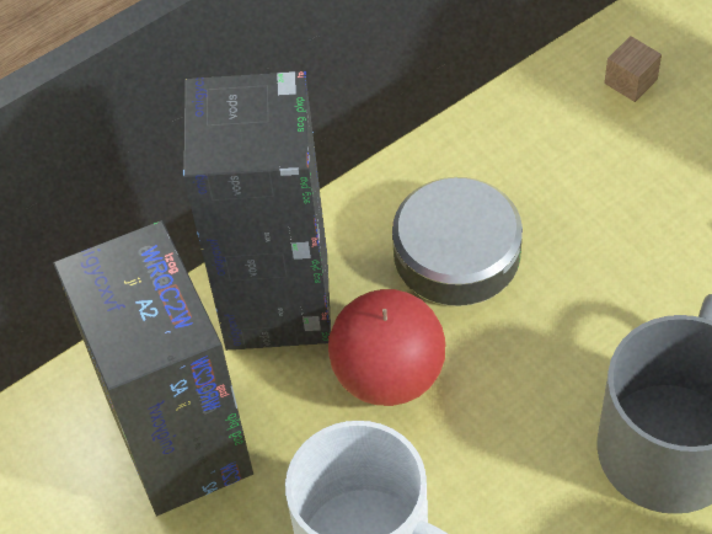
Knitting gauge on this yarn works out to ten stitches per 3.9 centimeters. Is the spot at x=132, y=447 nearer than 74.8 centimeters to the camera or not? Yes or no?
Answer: No
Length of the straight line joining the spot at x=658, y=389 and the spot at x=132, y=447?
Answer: 33.2 centimeters
